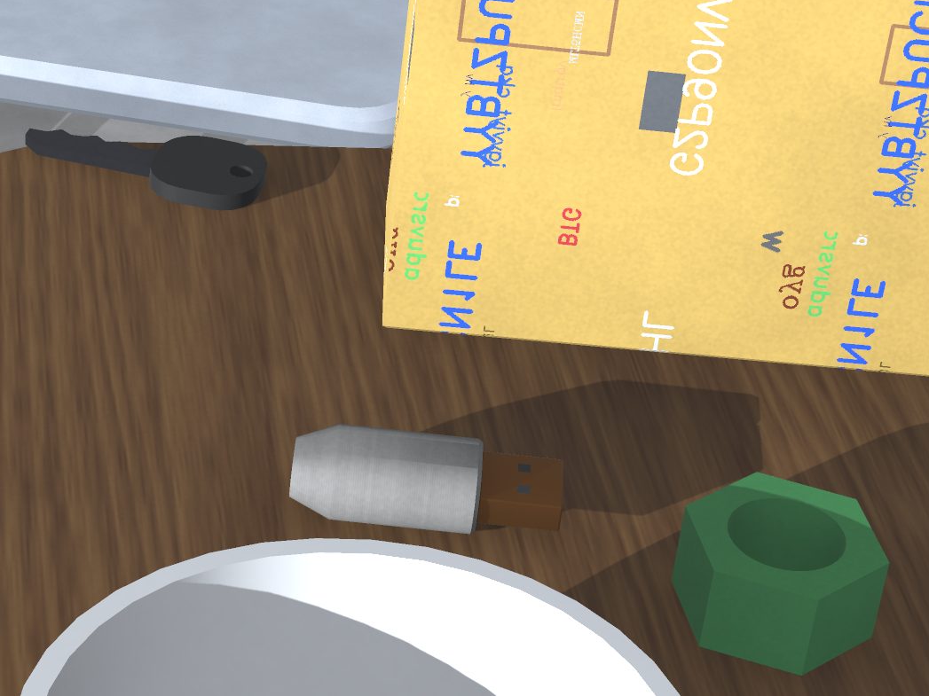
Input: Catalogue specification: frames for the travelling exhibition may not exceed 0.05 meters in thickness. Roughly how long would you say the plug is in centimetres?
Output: 3.9 centimetres or so.
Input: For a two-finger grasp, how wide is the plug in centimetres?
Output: Maybe 1.4 centimetres.
